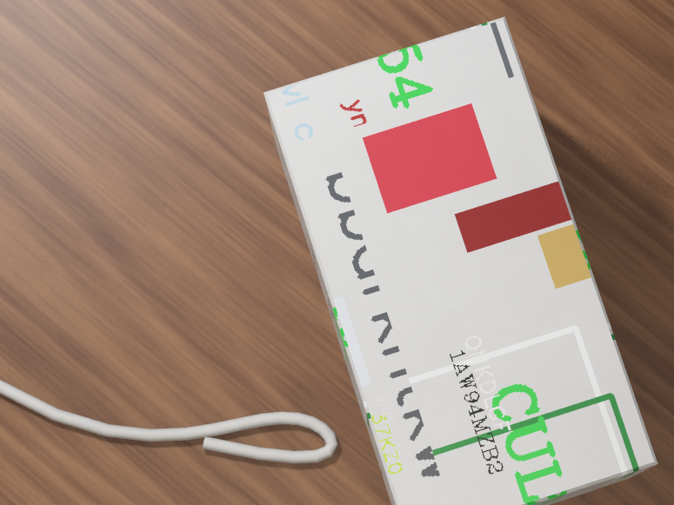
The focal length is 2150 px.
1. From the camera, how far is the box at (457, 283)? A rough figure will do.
The distance between the lens and the box at (457, 283) is 56 centimeters.
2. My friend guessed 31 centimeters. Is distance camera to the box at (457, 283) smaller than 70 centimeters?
yes
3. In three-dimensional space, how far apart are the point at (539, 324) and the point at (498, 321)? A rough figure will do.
A string stretched from the point at (539, 324) to the point at (498, 321) would measure 1 centimeter.
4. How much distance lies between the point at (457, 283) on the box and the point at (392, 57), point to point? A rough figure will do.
The Euclidean distance from the point at (457, 283) on the box to the point at (392, 57) measures 6 centimeters.
